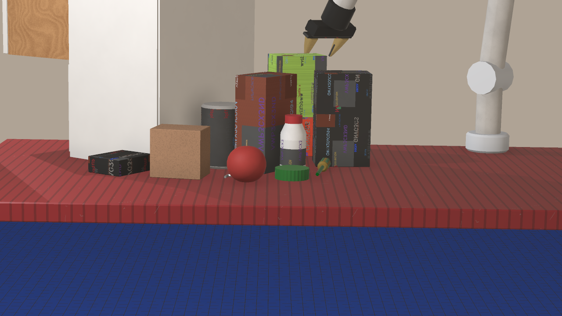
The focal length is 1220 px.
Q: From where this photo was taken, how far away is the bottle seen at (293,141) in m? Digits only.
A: 2.1
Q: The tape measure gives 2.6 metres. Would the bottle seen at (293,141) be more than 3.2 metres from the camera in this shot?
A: no
